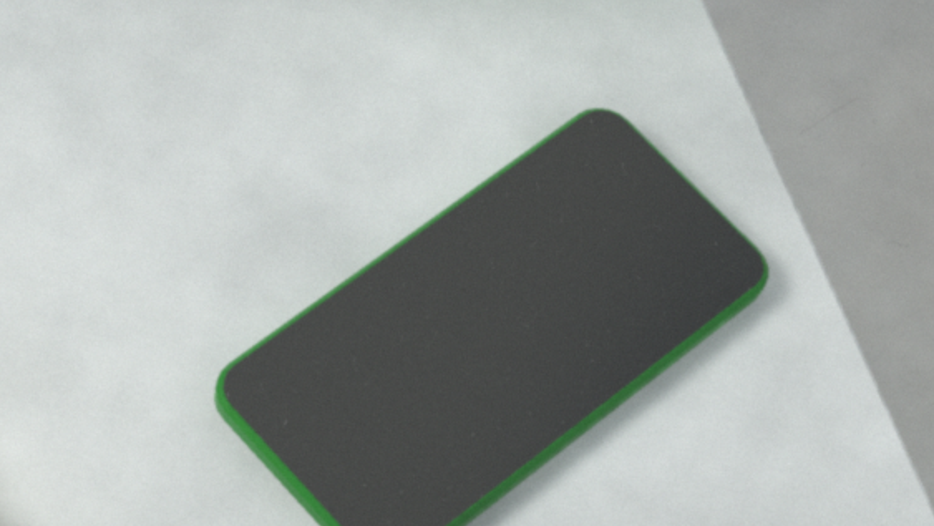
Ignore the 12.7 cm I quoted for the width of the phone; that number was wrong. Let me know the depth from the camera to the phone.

approx. 71.3 cm

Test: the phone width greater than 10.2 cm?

no

